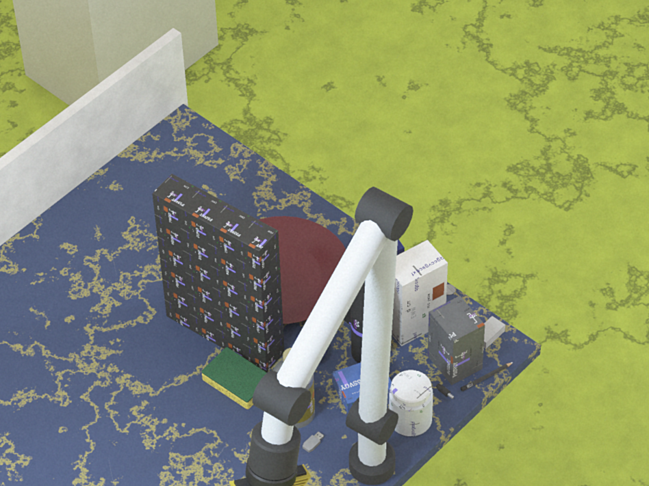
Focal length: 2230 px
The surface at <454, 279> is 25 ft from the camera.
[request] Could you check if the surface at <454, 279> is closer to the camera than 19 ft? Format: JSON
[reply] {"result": false}
